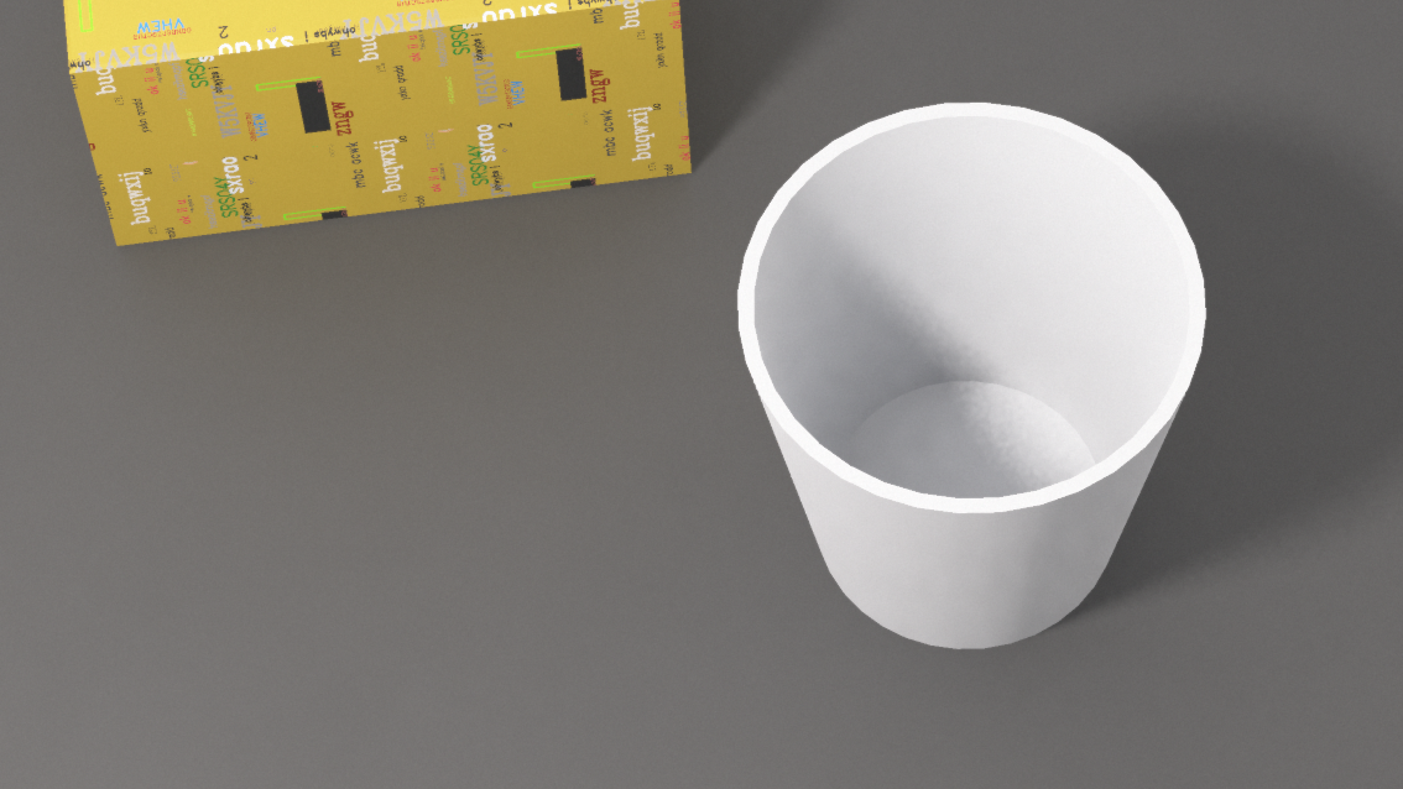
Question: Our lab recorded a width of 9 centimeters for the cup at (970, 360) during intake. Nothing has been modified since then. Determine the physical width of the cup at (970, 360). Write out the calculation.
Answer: Physical span ~ 9.0 cm, as given
So the width is 9.0 cm.
